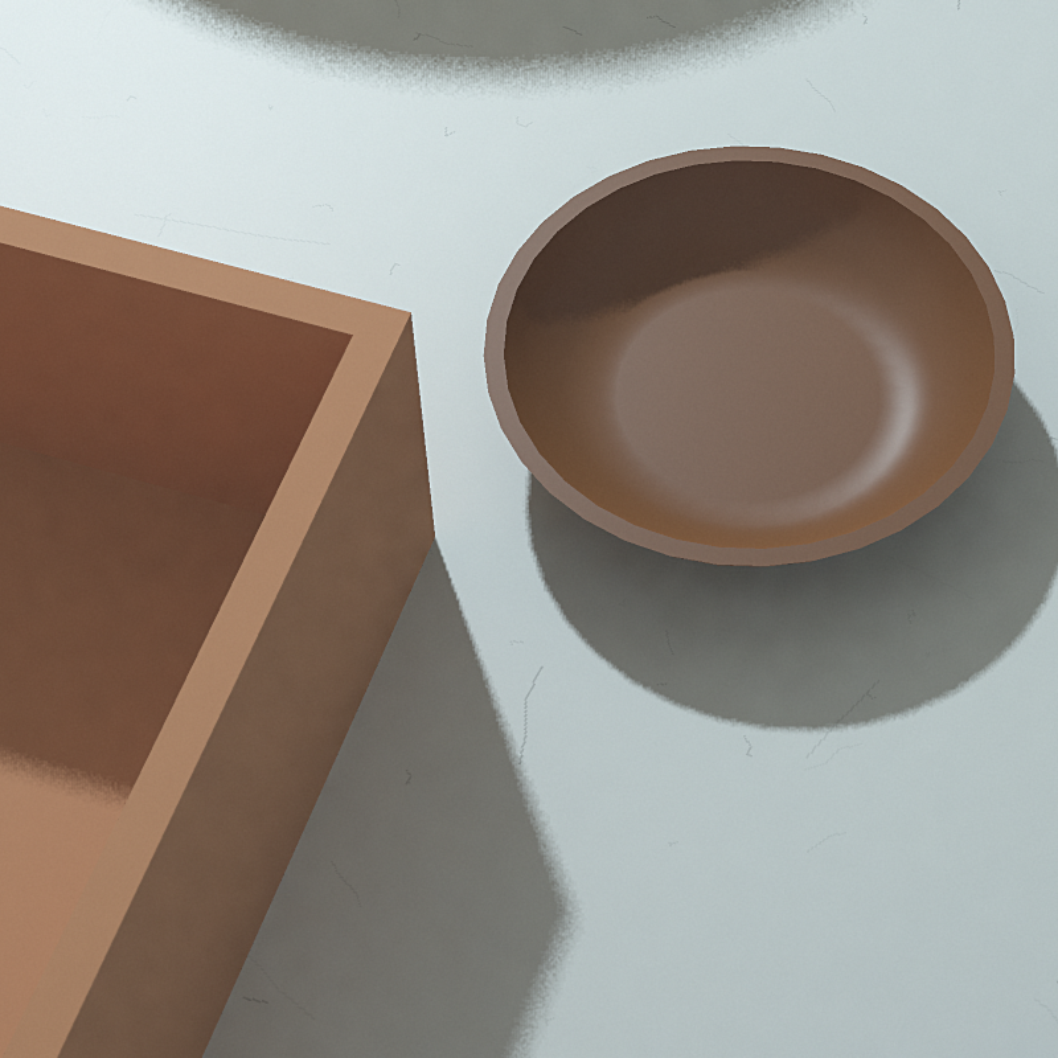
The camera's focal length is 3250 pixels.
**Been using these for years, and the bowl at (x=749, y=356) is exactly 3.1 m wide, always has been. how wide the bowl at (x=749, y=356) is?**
3.1 m can't be right. It looks like about 3.1 in.

